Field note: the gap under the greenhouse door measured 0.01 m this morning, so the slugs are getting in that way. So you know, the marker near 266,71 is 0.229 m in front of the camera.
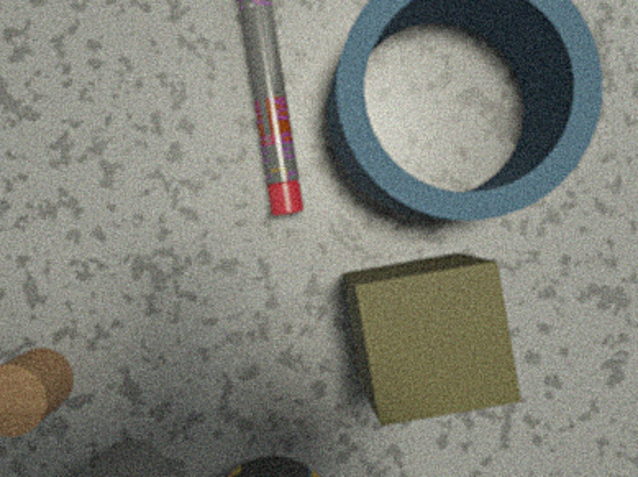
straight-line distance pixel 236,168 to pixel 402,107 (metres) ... 0.069
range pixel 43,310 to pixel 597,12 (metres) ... 0.245
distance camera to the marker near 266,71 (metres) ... 0.229
